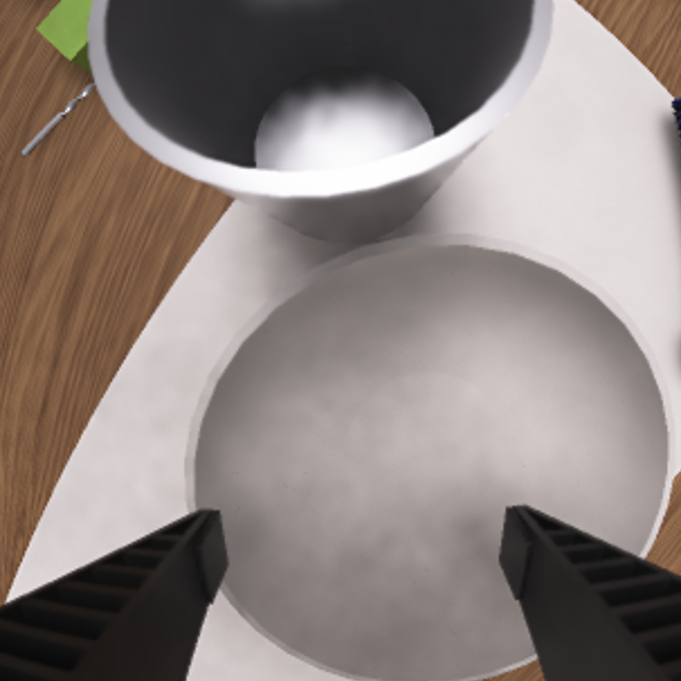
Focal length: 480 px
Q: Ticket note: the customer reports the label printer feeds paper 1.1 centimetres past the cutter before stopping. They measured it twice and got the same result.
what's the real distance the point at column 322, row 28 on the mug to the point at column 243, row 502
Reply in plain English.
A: The straight-line distance between the point at column 322, row 28 on the mug and the point at column 243, row 502 is 15.6 centimetres.
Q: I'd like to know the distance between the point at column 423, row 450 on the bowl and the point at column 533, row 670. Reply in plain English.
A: As the crow flies, the point at column 423, row 450 on the bowl to the point at column 533, row 670 is 15.2 centimetres.
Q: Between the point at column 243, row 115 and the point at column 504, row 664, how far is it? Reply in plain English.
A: The point at column 504, row 664 and the point at column 243, row 115 are 21 centimetres apart.
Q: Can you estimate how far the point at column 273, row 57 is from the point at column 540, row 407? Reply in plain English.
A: The distance from the point at column 540, row 407 to the point at column 273, row 57 is 15.3 centimetres.
